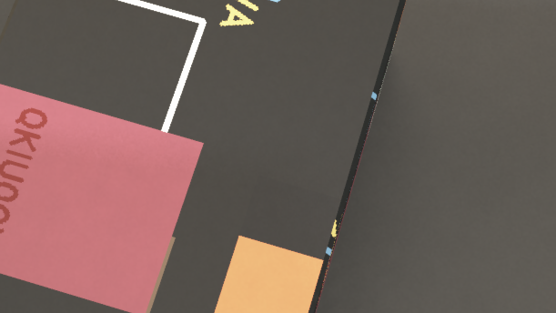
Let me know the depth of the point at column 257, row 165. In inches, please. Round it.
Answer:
Approx. 9in
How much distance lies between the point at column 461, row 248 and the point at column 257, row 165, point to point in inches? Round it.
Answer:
Approx. 3in
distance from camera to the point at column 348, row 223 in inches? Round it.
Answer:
Approx. 12in
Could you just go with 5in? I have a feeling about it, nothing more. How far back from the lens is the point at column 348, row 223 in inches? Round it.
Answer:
Approx. 12in
